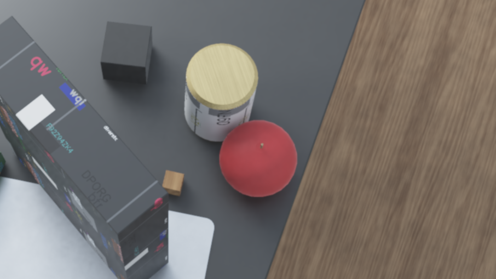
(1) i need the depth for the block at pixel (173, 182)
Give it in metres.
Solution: Relative to the camera, the block at pixel (173, 182) sits at a depth of 1.032 m.
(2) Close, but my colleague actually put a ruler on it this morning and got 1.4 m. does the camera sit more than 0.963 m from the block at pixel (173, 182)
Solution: Yes
